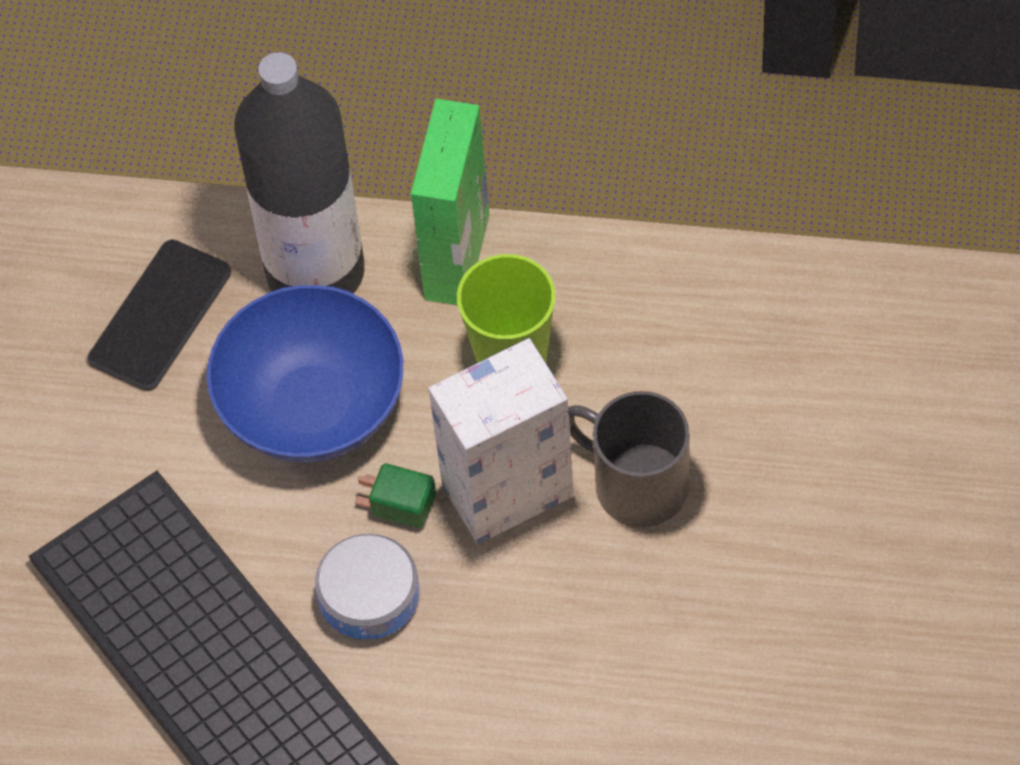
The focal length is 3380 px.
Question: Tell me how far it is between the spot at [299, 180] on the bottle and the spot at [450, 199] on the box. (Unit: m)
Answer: Approximately 0.13 meters

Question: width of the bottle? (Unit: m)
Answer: Approximately 0.09 meters

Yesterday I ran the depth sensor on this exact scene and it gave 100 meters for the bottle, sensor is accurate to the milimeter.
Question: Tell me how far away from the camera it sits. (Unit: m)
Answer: About 2.77 meters, going by the photo. Is 100 meters a typo?

